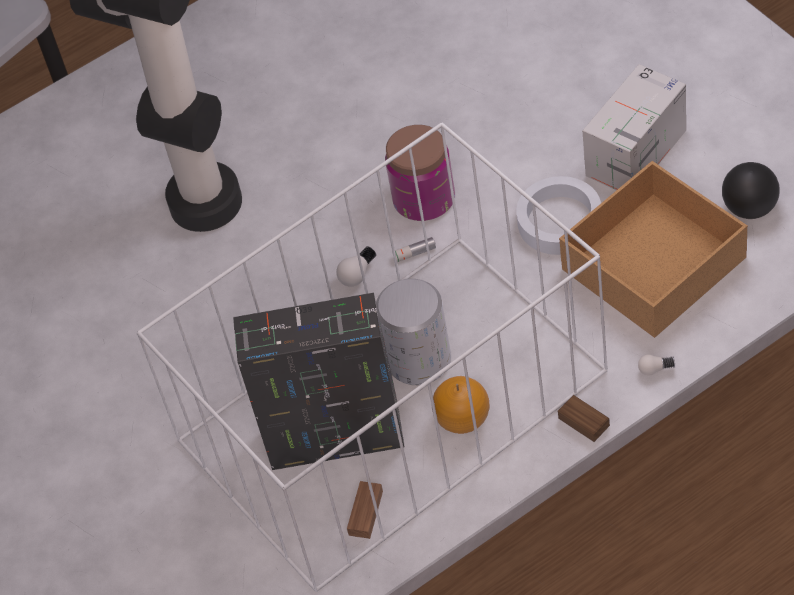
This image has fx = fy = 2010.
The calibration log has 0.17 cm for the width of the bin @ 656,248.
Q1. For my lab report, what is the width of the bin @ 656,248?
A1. I think there's been a mix-up: it looks like 0.17 m, not 0.17 cm.

